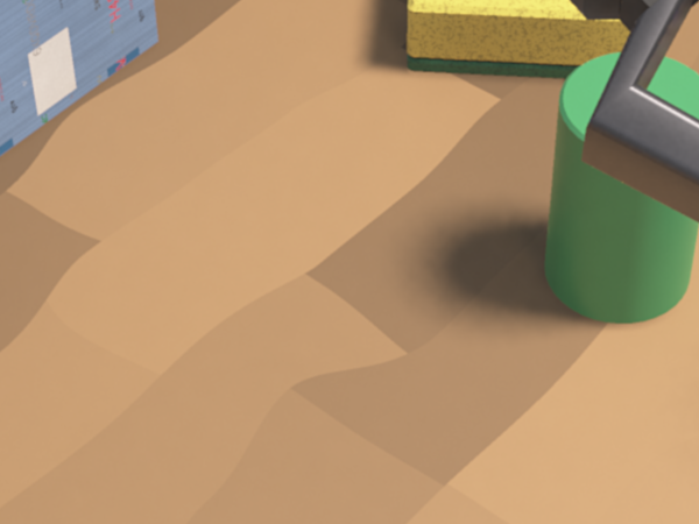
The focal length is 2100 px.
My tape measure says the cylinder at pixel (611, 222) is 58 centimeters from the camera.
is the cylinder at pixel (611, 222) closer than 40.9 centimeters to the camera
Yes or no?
No.
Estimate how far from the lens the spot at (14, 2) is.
Roughly 62.9 centimeters.
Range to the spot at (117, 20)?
Roughly 67.3 centimeters.
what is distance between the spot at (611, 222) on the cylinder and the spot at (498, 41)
Roughly 11.3 centimeters.
